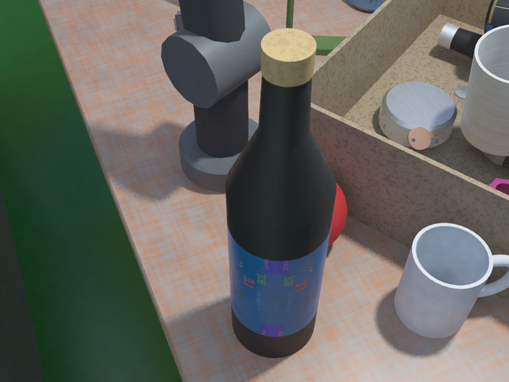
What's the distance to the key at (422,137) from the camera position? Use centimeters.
66.6 centimeters
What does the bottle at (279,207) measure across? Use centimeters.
7.4 centimeters
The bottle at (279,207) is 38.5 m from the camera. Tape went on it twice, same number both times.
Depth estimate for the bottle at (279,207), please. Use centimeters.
It looks closer to 38.5 centimeters, so I'd double-check that 38.5 m.
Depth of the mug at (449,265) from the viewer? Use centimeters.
56 centimeters
